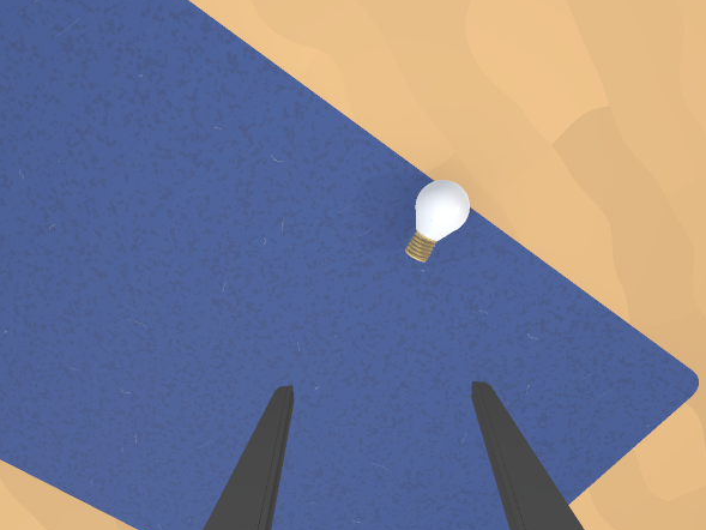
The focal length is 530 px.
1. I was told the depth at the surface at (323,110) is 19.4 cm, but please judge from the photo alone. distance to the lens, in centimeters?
Maybe 24.4 cm.
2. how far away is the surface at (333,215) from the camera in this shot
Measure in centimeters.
Approximately 26.2 cm.
